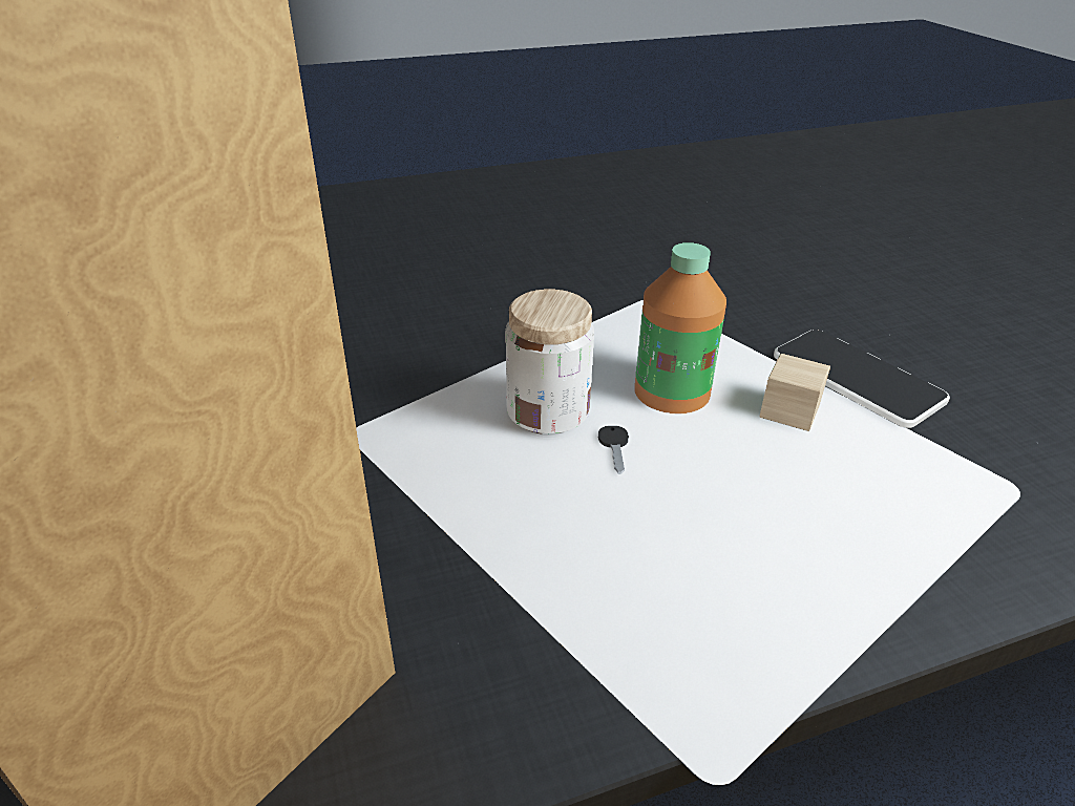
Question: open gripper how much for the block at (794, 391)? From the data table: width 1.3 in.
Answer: 1.3 in

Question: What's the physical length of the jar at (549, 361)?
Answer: 3.5 in

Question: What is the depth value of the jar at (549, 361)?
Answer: 18.1 in

